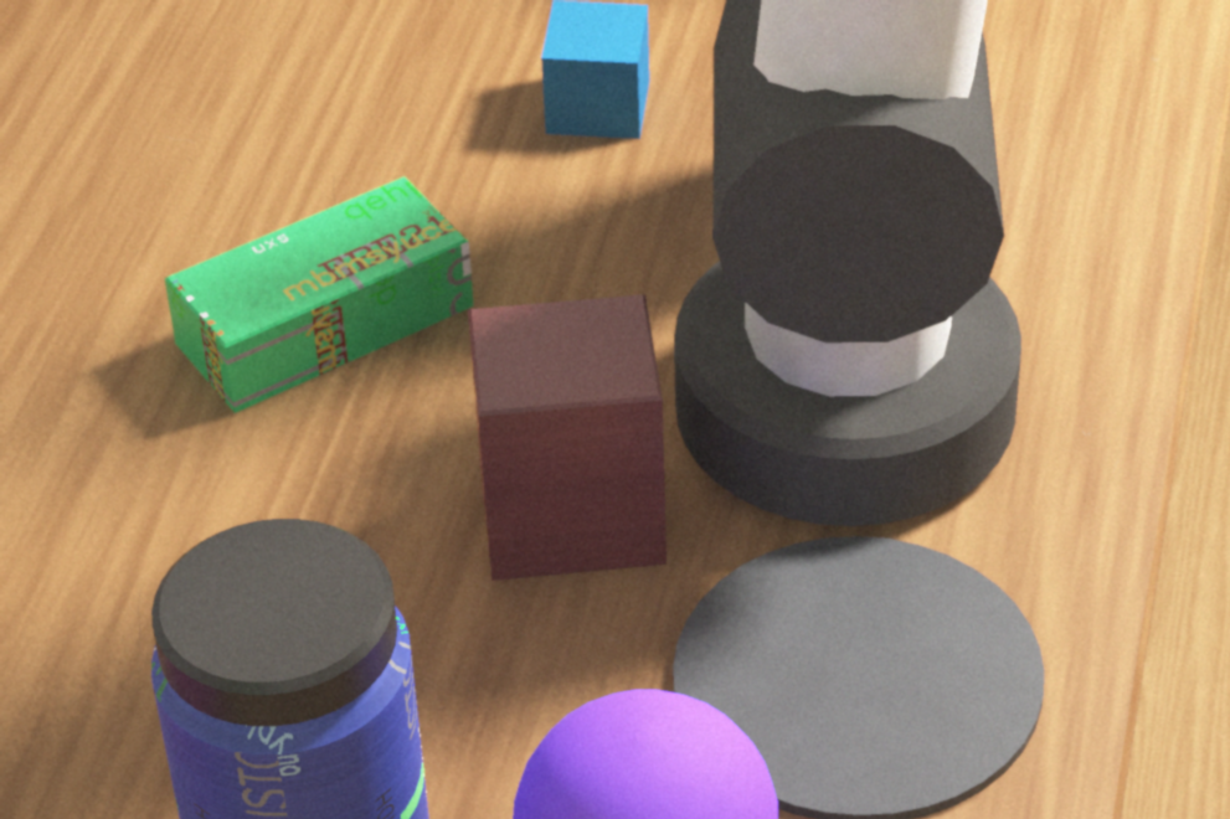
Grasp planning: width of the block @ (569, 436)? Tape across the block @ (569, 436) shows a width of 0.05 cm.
About 0.05 metres, going by the photo. Is 0.05 cm a typo?
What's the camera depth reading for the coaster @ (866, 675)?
Roughly 0.867 metres
